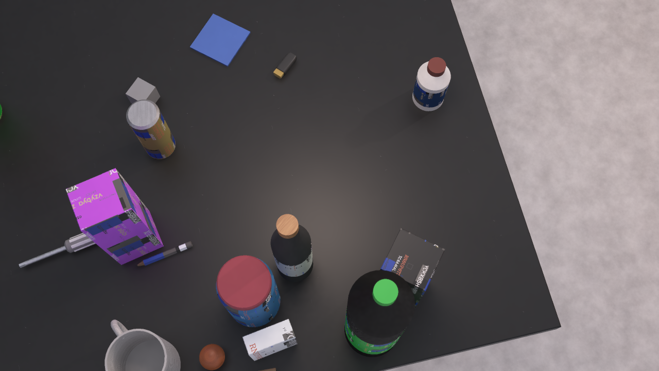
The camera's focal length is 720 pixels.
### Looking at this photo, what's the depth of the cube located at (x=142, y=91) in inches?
49.4

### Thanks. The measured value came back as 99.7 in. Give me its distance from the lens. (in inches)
99.7

